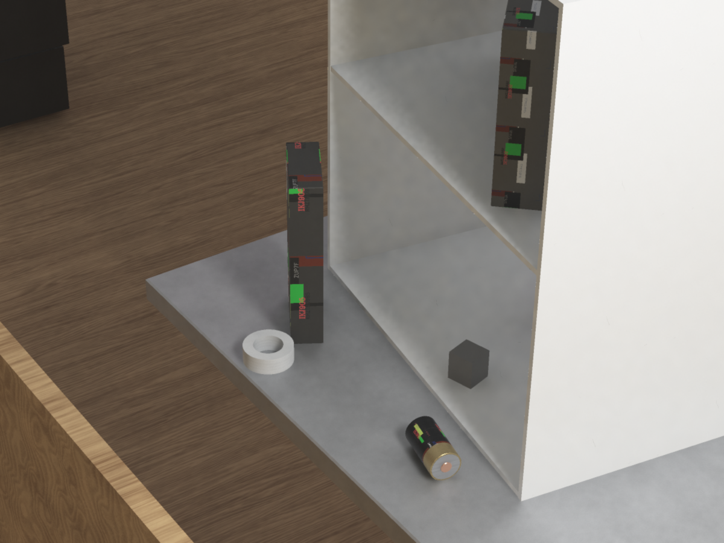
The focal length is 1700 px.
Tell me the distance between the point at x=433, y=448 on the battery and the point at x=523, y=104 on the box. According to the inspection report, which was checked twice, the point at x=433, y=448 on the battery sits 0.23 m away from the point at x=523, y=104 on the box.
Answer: It comes to 0.23 m.
